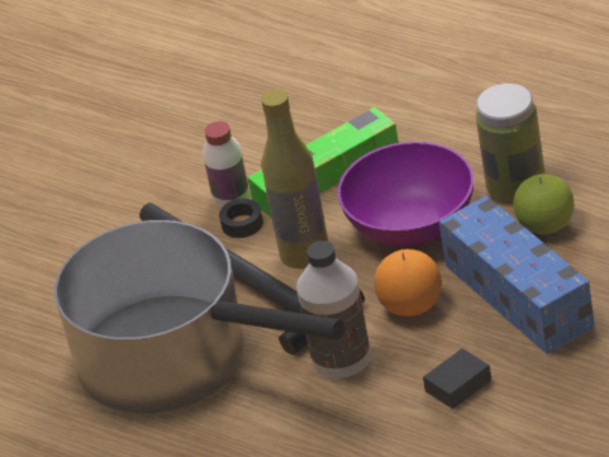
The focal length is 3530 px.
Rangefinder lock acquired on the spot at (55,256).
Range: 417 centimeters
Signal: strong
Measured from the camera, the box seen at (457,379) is 387 centimeters away.
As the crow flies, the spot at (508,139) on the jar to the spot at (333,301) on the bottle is 33 centimeters.
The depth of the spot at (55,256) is 417 centimeters.
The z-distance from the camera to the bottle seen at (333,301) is 386 centimeters.
